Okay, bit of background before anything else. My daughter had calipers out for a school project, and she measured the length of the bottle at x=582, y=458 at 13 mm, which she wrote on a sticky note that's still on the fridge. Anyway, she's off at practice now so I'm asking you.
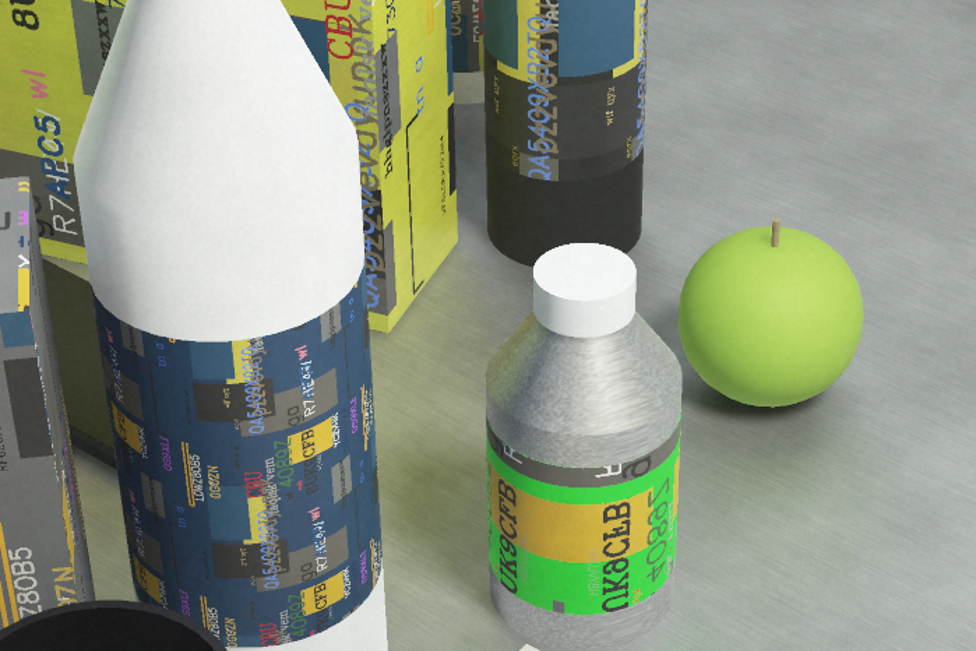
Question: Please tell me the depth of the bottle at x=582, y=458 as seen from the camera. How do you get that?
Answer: 13 mm can't be right, so I'll go by the picture.
True span ≈ 13.0 cm
Edge pixels: (584, 243), (584, 648)
Span in pixels = 648 − 243 = 405 px
Focal length ≈ 2460 px
Depth = focal length × true span ÷ span in pixels = 2460 × 13.0 ÷ 405 = 79.0 cm
